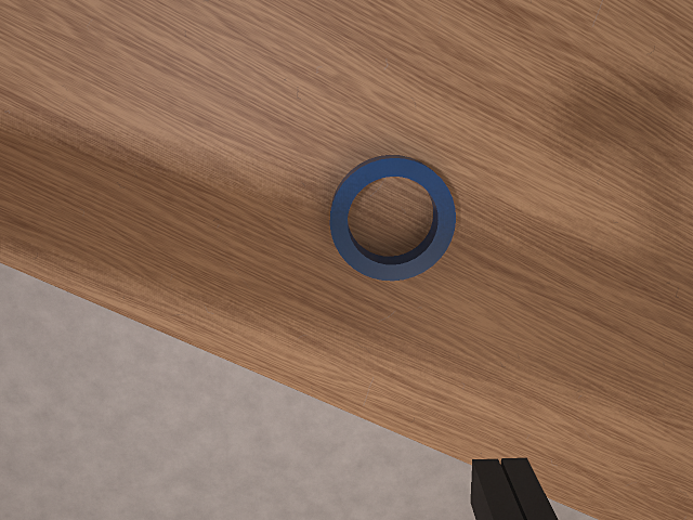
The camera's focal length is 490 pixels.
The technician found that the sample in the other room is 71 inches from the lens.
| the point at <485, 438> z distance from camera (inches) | 20.1 |
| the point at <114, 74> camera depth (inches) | 15.7 |
